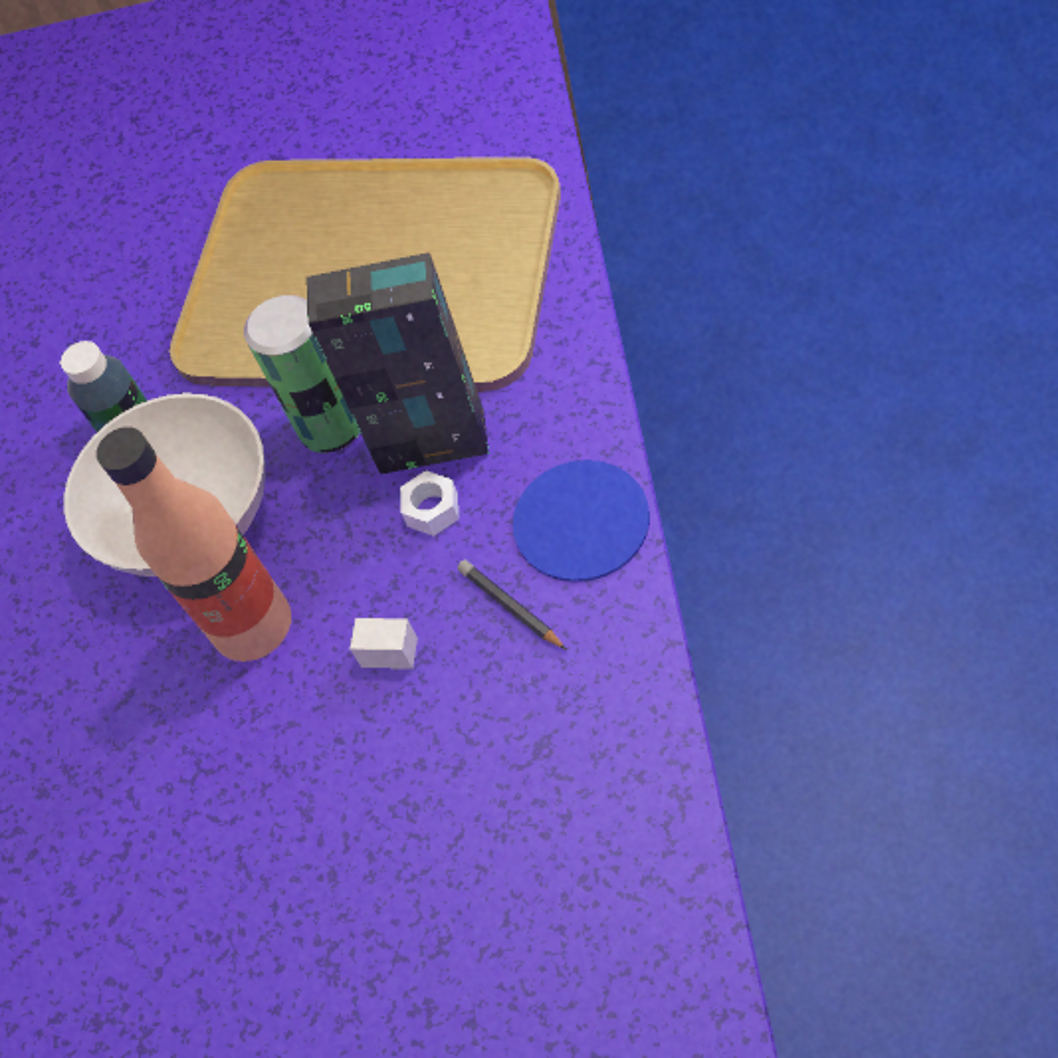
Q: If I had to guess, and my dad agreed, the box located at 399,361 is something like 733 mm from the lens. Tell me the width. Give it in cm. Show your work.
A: Depth: about 96.7 cm
Edge pixels: (337, 385), (461, 343)
Size in pixels = sqrt((461 - 337)^2 + (385 - 343)^2) = 131 px
Focal length: about 1410 px
Actual size = depth * size in pixels / focal length = 96.7 * 131 / 1410 = 9.0 cm
